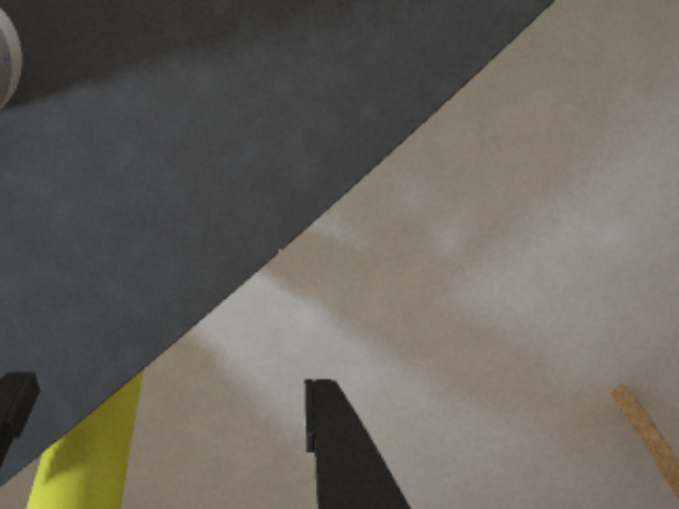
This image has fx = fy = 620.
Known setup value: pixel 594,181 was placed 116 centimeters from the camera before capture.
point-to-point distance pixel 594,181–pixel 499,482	92 centimeters
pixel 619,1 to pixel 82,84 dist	104 centimeters
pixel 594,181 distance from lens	116 centimeters
